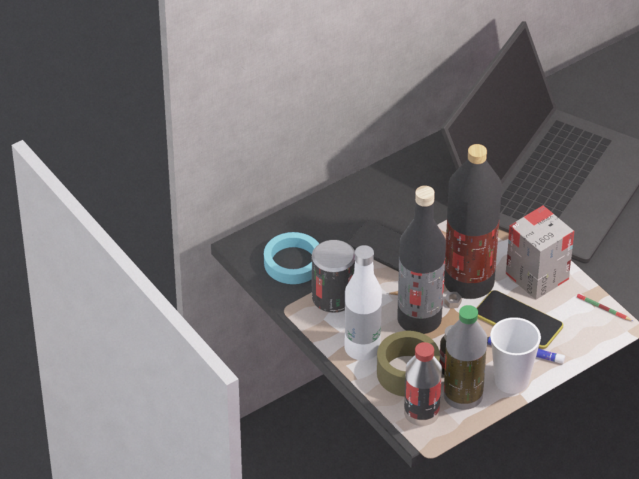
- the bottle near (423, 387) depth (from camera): 4 m.
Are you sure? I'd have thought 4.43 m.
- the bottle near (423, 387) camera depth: 4 m.
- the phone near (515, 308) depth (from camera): 4.24 m.
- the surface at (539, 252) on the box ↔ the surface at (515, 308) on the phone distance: 0.12 m.
